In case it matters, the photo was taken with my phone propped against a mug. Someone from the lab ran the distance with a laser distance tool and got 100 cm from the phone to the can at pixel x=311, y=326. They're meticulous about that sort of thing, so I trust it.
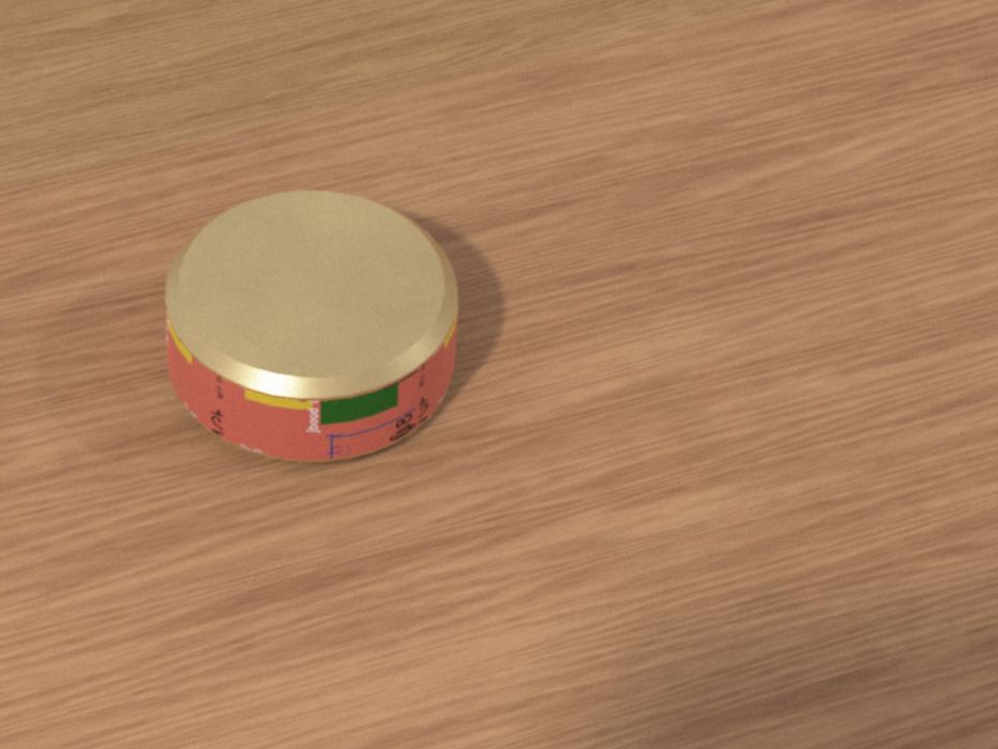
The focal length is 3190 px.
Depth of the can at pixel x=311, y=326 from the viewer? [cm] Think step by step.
Depth = 100.0 cm (given)
Answer: 100.0 cm
